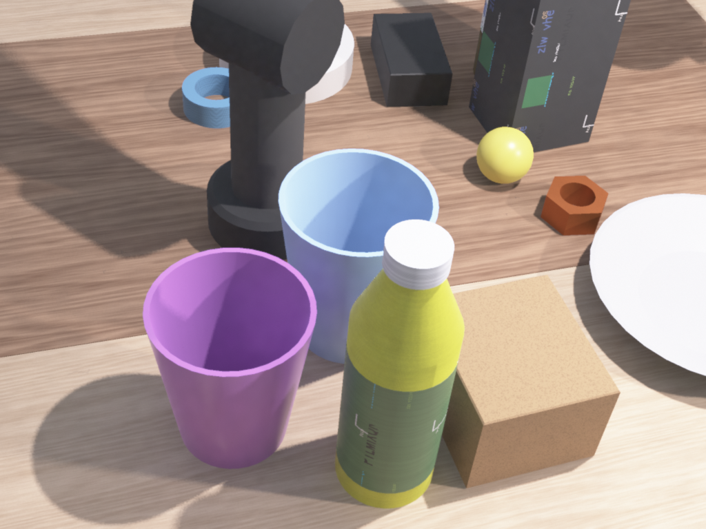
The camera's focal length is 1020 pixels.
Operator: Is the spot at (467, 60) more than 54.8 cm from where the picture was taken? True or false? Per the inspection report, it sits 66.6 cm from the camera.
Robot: true
